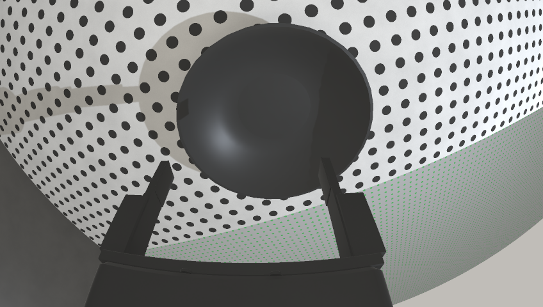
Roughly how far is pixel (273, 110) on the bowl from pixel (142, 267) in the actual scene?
Around 20.1 centimetres
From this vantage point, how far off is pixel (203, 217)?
Around 35.2 centimetres
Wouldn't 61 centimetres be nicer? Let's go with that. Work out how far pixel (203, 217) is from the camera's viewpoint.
Around 35.2 centimetres
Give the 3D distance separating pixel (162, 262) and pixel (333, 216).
Around 8.4 centimetres
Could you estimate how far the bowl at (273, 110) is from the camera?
Around 24.9 centimetres
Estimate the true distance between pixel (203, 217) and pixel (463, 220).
Around 257.7 centimetres
